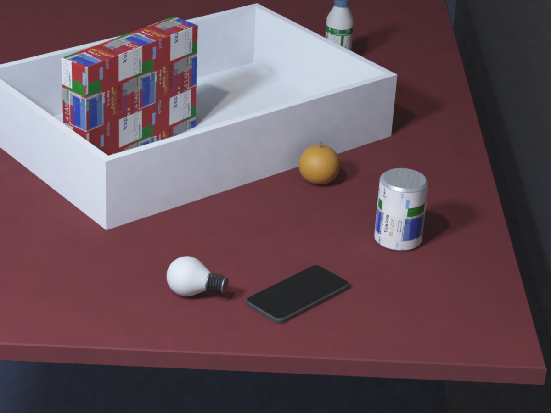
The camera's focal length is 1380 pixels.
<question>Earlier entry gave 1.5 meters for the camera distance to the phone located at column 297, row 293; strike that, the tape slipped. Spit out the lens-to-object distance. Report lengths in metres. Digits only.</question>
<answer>2</answer>
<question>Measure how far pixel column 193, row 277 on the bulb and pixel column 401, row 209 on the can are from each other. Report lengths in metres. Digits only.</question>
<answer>0.35</answer>
